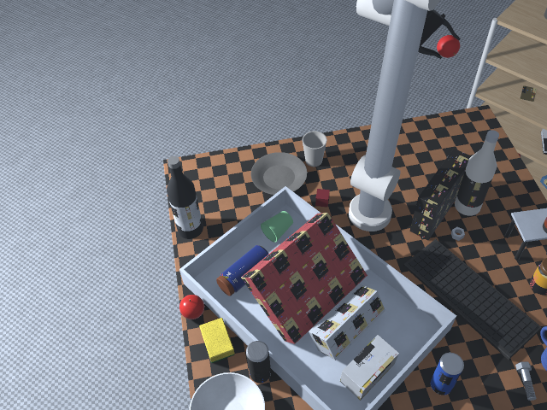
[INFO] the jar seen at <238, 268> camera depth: 1.61 m
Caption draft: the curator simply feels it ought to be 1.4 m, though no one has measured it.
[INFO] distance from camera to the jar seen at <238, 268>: 1.61 m
